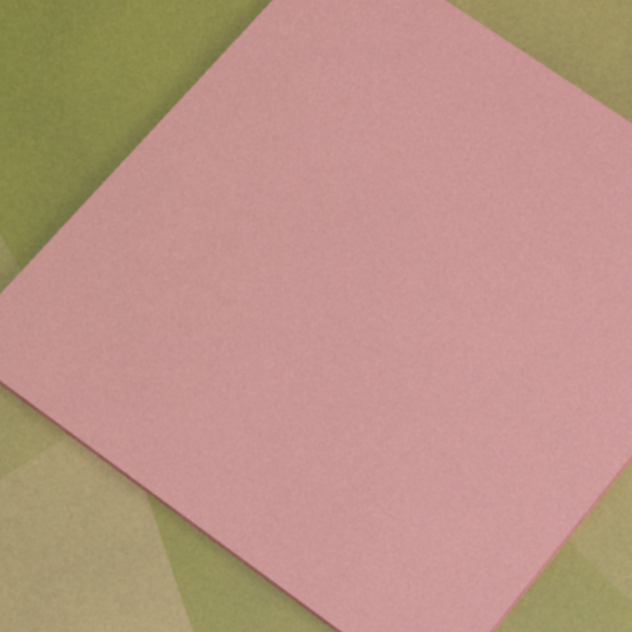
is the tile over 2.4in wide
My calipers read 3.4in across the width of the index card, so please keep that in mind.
yes

